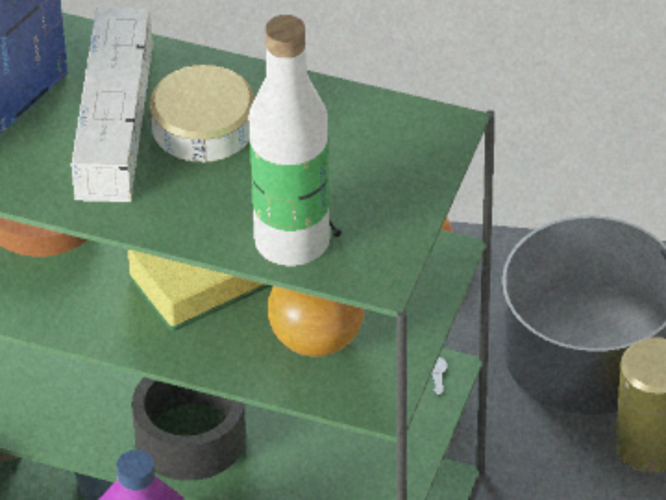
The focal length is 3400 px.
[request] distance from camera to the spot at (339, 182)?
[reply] 2.75m.
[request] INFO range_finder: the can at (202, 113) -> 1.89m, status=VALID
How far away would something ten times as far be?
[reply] 18.9m.
